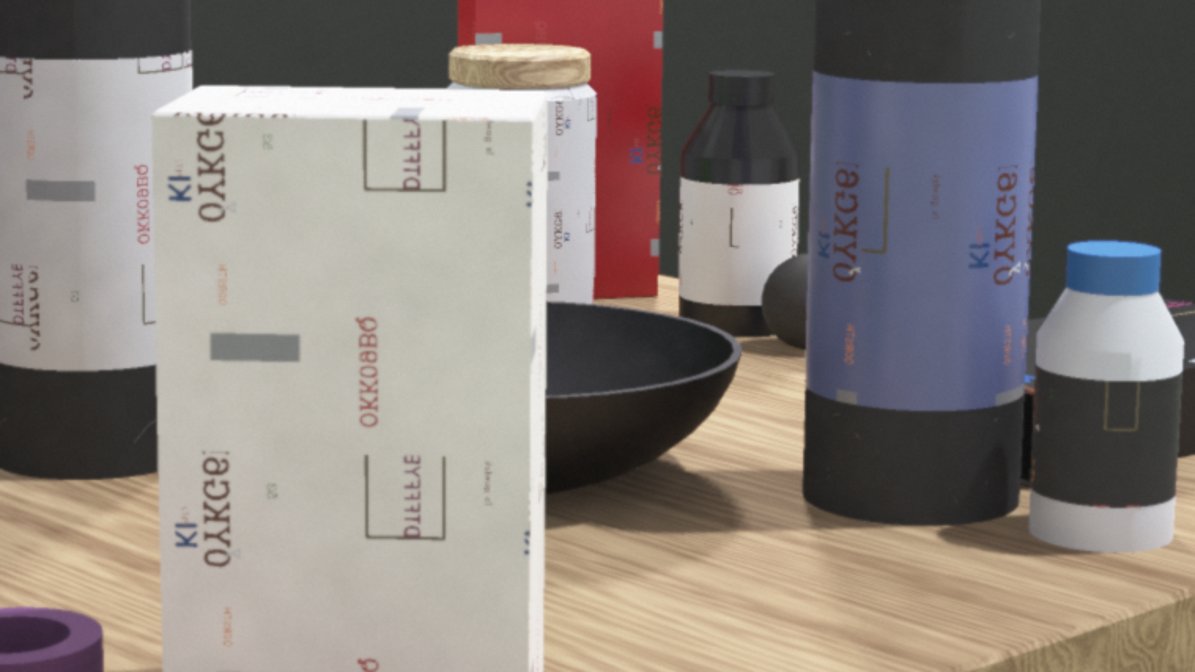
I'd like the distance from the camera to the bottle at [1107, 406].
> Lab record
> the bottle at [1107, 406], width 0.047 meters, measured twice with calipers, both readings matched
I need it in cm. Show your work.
Real span ≈ 4.7 cm (from the question)
Edge pixels: (1035, 393), (1180, 400)
Span in the image = √((1180 − 1035)² + (400 − 393)²) = 145 px
Focal length ≈ 2580 px
Depth = focal length × real span ÷ span in the image = 2580 × 4.7 ÷ 145 = 83.6 cm
